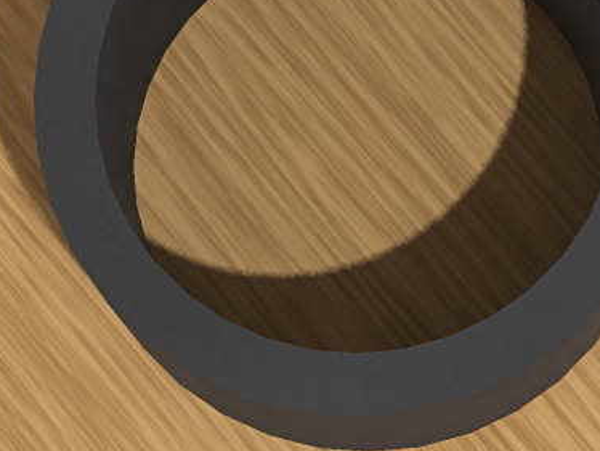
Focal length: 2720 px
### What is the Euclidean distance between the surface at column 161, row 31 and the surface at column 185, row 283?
Around 4.1 centimeters

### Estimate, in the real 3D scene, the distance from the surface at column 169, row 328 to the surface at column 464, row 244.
Around 6.7 centimeters

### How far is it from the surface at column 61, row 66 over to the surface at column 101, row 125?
Around 1.1 centimeters

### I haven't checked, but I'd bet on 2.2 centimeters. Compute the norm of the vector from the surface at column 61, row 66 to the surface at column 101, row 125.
Around 1.1 centimeters

